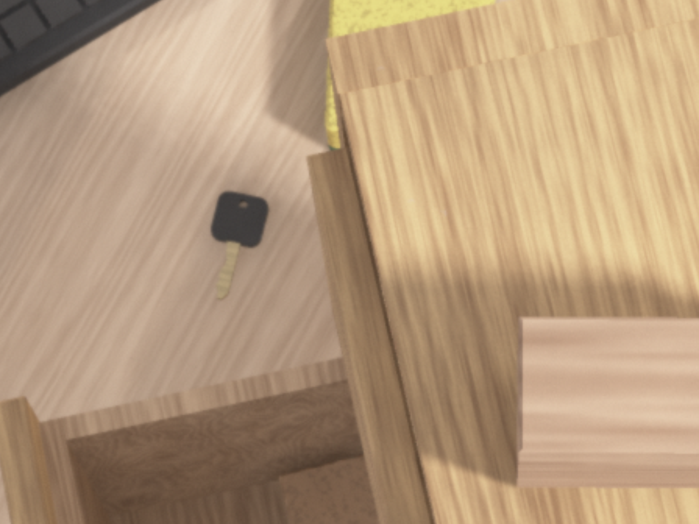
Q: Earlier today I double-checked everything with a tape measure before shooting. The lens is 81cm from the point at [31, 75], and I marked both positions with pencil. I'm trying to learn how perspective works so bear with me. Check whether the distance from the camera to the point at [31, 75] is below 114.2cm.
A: Yes
